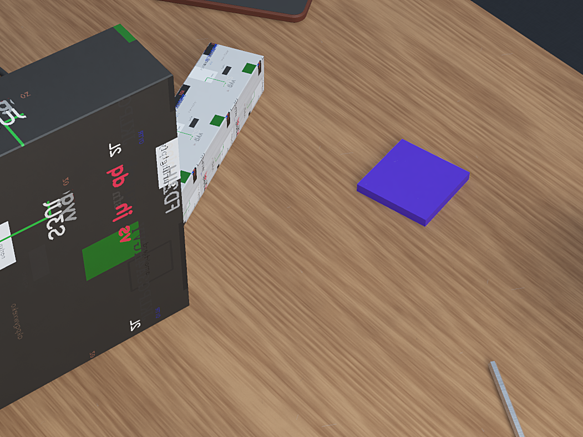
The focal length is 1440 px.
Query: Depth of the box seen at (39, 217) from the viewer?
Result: 84.6 centimeters
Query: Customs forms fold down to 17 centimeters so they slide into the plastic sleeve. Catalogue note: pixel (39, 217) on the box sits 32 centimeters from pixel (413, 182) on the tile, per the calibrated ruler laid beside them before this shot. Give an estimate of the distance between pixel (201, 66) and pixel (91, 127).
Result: 28.9 centimeters
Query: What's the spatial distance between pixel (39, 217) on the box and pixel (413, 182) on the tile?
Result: 32 centimeters
